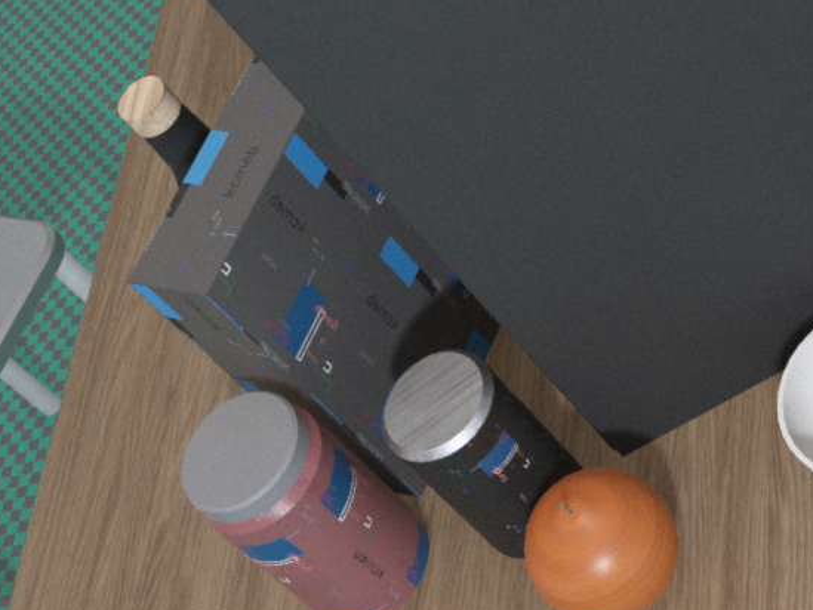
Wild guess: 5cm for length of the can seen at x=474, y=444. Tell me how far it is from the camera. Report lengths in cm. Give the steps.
Real size ≈ 9.9 cm
Edges: (404, 372), (536, 504)
Apparent size = √((536 - 404)² + (504 - 372)²) = 187 px
Focal length ≈ 2230 px
Distance from the camera = focal length · real size / apparent size = 2230 · 9.9 / 187 = 118.1 cm
